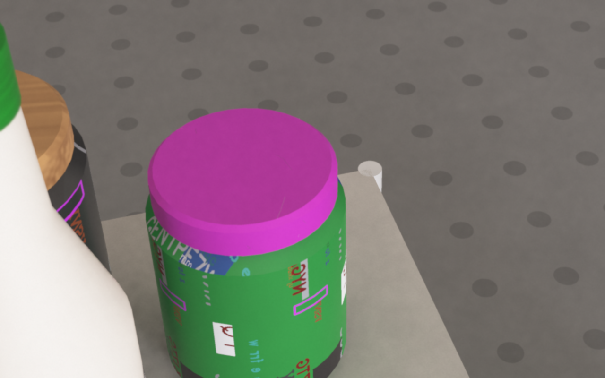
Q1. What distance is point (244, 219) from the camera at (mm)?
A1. 385 mm.

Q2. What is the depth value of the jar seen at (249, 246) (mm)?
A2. 388 mm.

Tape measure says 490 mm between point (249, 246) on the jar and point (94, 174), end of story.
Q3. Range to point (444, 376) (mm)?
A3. 423 mm.

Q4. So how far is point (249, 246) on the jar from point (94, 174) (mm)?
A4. 490 mm.

